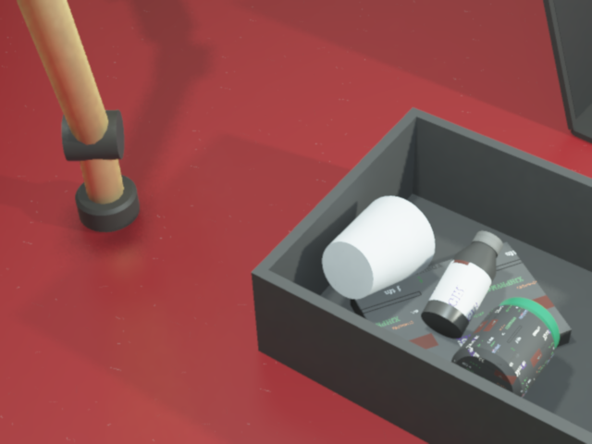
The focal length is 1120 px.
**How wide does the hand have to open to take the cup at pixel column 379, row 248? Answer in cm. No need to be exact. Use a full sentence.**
Width-wise, the cup at pixel column 379, row 248 comes in at 8 cm.

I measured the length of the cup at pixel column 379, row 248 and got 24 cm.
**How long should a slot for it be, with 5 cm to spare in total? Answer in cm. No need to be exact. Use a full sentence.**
Going by the figure you gave, it's 29 cm.

